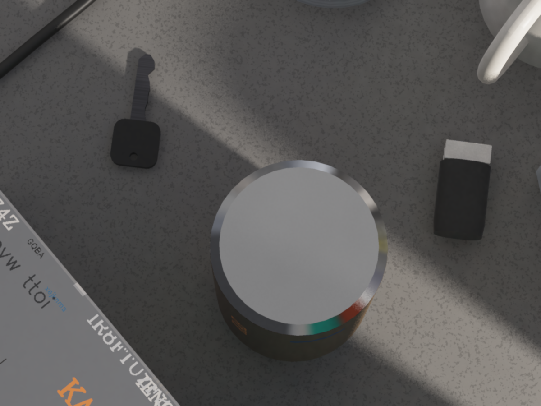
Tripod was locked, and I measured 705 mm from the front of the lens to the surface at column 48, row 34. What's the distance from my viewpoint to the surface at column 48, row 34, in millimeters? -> 705 mm
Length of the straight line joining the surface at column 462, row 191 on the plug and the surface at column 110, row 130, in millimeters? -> 155 mm
